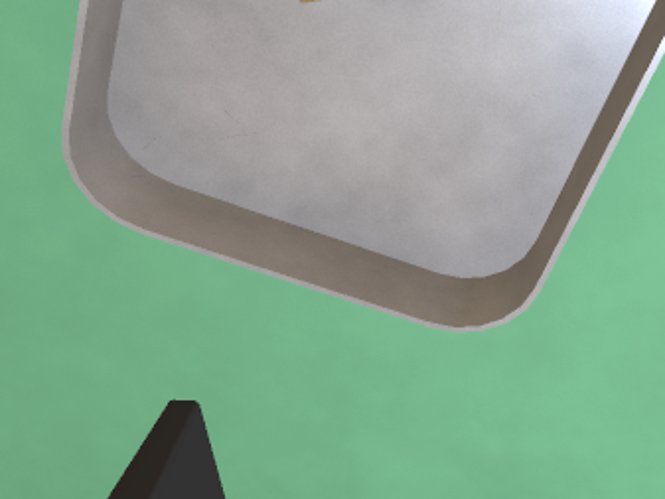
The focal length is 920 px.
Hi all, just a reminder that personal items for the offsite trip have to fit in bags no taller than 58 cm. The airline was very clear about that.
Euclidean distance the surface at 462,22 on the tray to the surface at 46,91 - 17 cm
